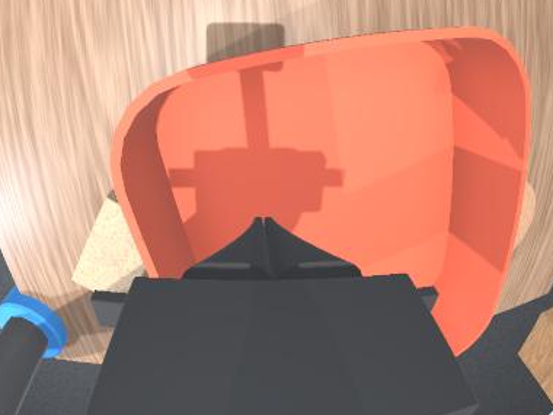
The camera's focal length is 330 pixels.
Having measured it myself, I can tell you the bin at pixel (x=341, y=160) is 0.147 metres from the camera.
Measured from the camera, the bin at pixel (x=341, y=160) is 0.147 metres away.
